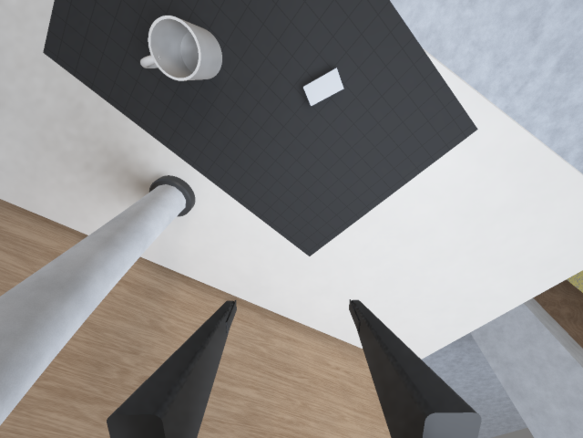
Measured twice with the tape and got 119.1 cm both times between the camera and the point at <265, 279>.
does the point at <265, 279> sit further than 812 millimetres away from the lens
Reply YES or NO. YES
